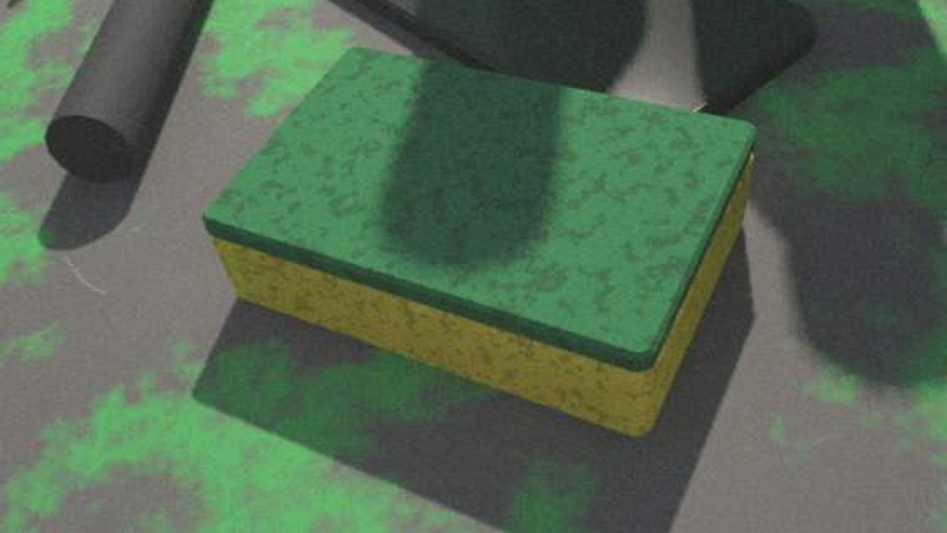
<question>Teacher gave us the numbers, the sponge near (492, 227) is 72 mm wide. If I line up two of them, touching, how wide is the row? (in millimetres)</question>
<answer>144 mm.</answer>
